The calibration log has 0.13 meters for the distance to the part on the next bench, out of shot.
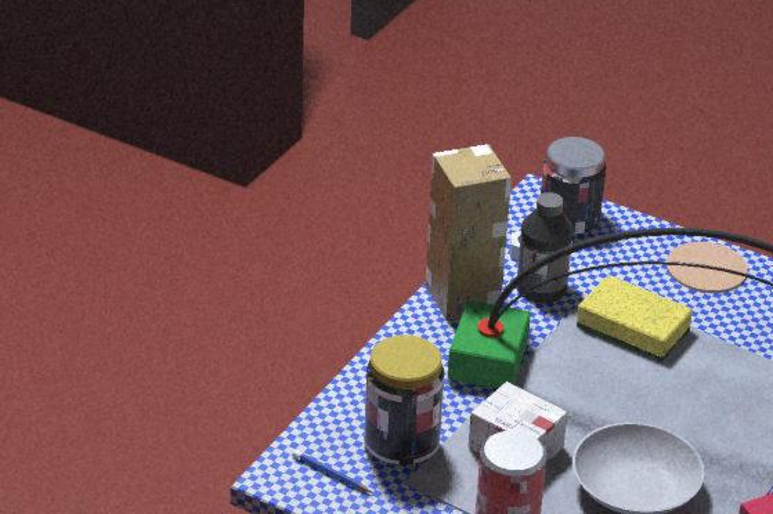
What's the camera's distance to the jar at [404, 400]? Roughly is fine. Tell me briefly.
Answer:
The depth of the jar at [404, 400] is 2.3 meters.
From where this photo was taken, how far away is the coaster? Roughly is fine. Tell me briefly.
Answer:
The z-distance from the camera to the coaster is 2.6 meters.
